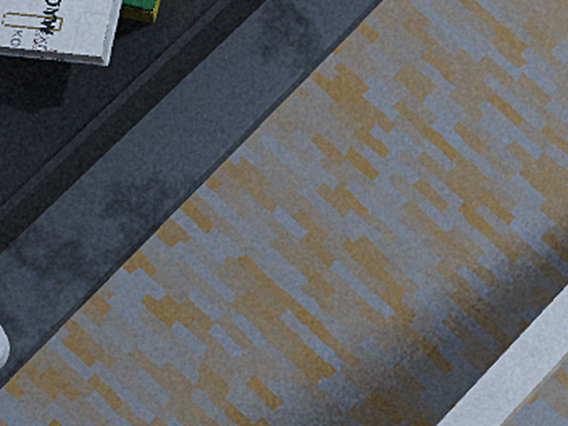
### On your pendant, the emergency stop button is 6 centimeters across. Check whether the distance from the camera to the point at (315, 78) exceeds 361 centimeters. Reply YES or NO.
NO.

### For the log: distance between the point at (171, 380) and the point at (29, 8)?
About 75 centimeters.

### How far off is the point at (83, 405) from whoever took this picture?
About 222 centimeters.

